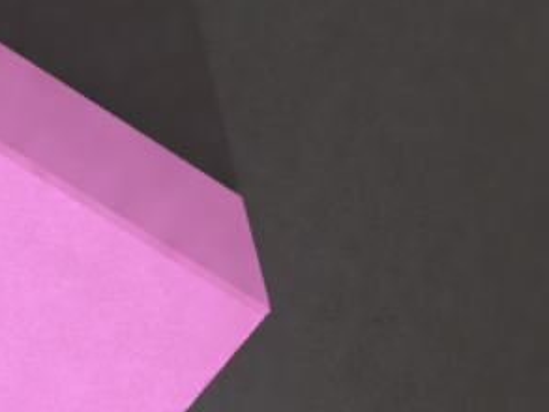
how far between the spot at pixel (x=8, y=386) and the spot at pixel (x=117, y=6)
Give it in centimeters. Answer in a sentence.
That's roughly 7 cm.
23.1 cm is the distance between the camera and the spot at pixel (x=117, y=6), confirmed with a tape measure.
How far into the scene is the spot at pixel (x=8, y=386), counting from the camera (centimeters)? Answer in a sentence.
The depth is 21 cm.
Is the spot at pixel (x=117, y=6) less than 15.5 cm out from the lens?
No
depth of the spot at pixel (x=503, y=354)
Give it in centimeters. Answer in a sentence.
It's 27.2 cm away.
